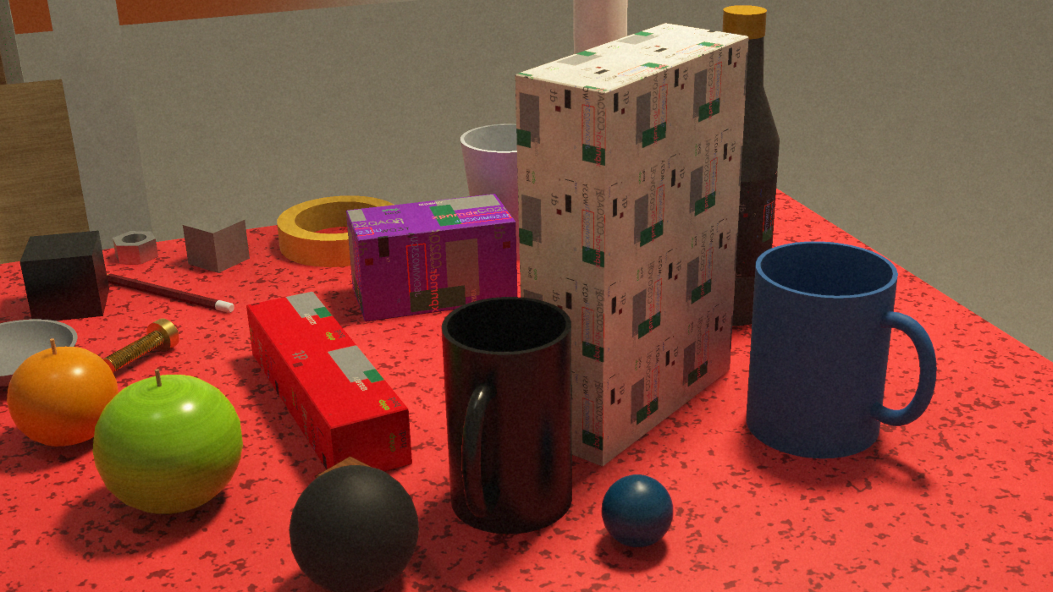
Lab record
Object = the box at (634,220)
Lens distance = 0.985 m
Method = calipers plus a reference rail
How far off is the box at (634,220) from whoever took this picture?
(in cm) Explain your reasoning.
Distance from the camera = 98.5 cm, as given
So the depth is 98.5 cm.
